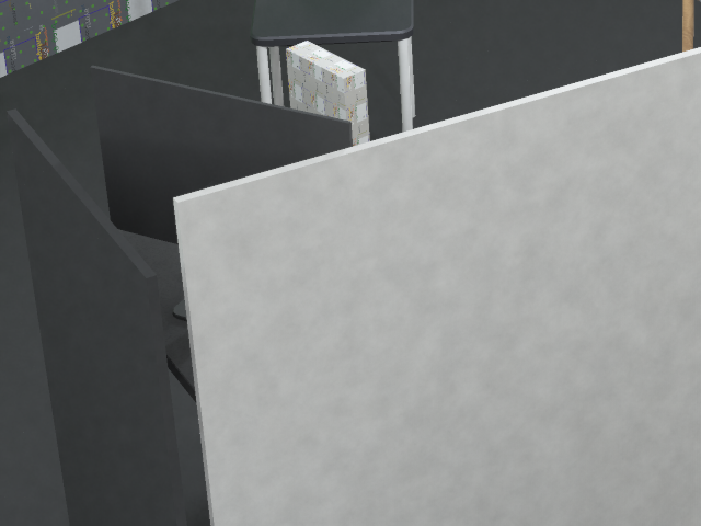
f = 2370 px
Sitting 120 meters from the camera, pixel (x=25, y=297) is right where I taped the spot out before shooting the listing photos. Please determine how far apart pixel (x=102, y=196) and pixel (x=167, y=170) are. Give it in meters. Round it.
Approximately 2.1 meters.
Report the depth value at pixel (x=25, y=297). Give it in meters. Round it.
Roughly 6.2 meters. The 120 meters figure must have the wrong number or unit.
